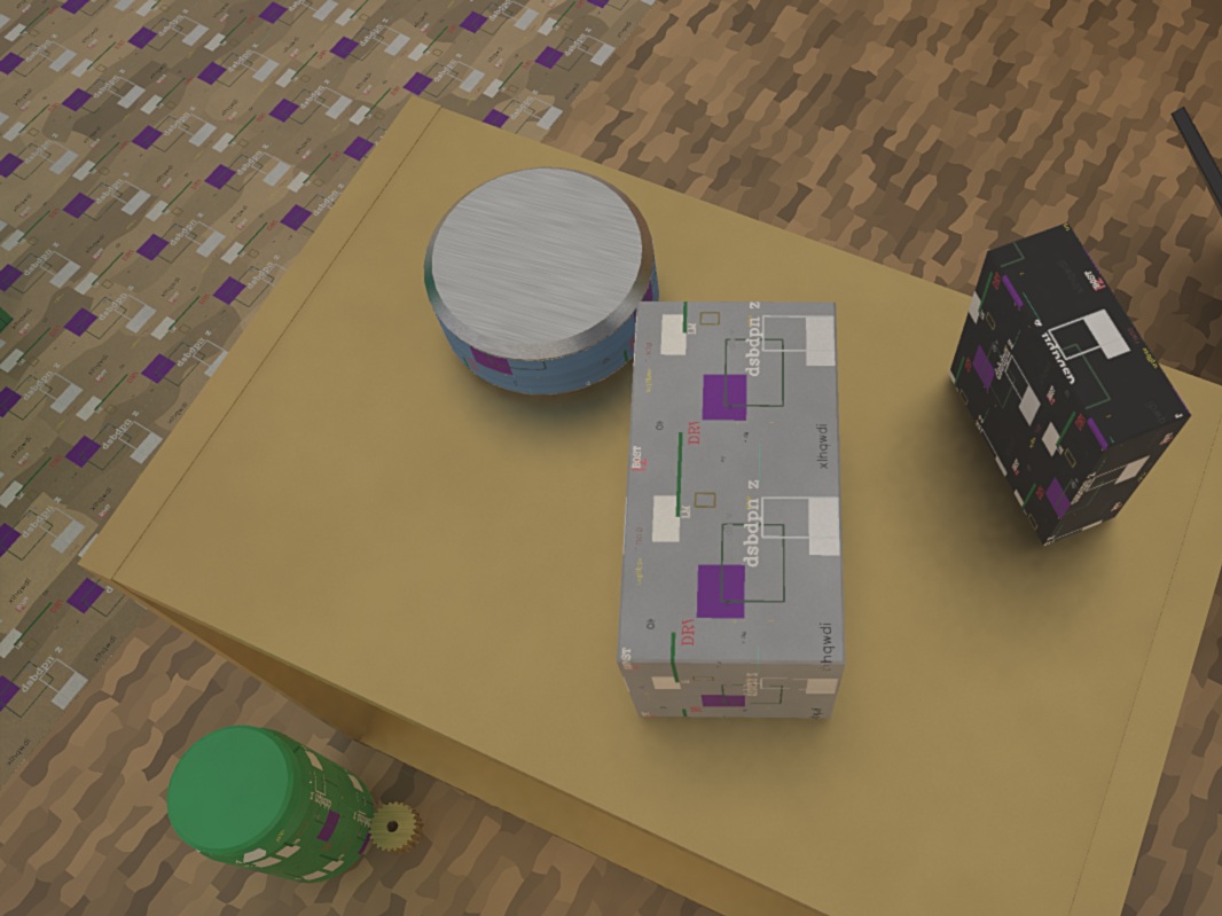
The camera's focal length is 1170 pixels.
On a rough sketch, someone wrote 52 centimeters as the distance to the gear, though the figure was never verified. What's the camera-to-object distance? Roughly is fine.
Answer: 66 centimeters
